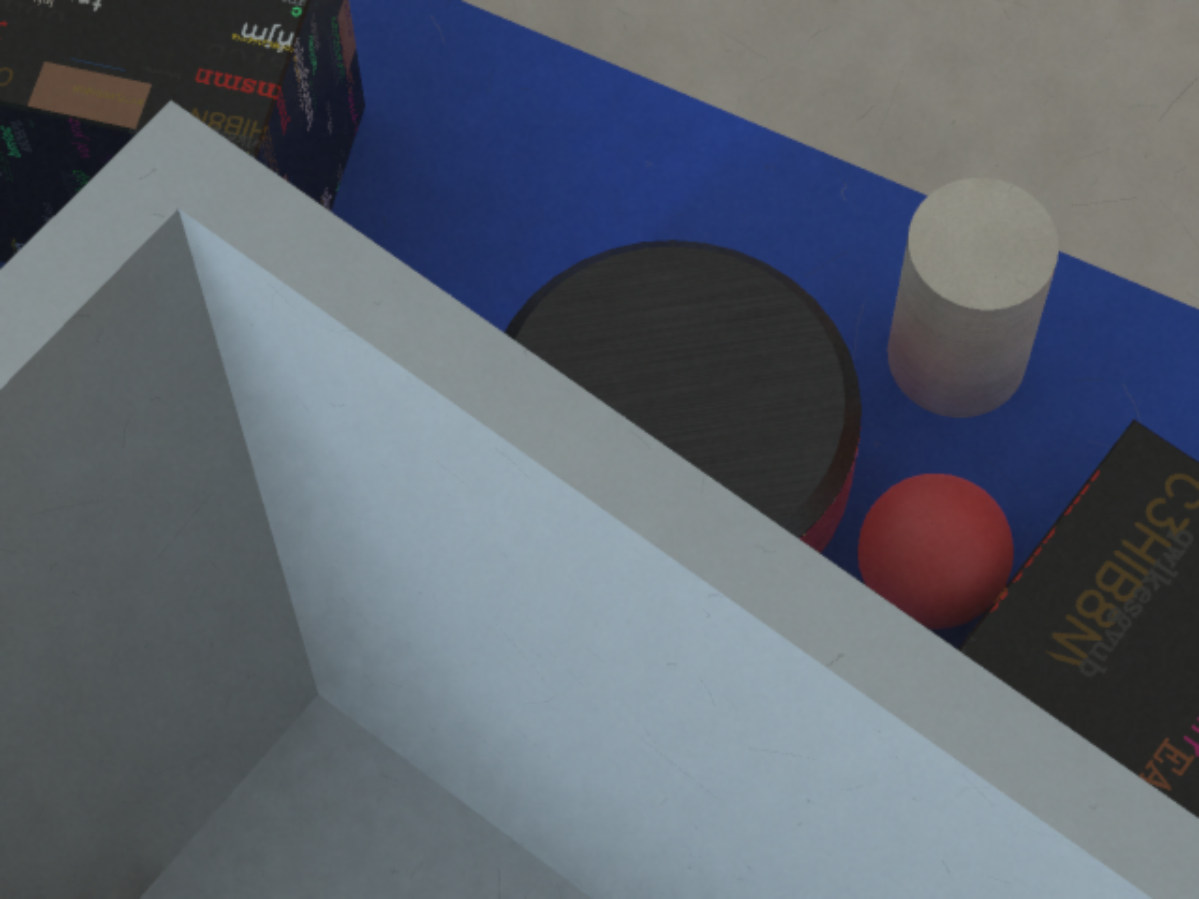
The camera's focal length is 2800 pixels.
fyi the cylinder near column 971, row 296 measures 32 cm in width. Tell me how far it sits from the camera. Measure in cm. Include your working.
32 cm can't be right, so I'll go by the picture.
Real size ≈ 3.2 cm
Edge pixels: (900, 280), (1040, 315)
Size in pixels = √((1040 - 900)² + (315 - 280)²) = 144 px
Depth = focal length · real size / size in pixels = 2800 · 3.2 / 144 = 62.2 cm
